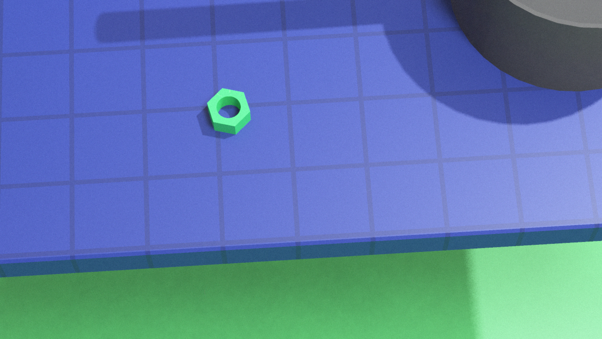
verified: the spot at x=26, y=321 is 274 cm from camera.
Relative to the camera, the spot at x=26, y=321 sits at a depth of 274 cm.
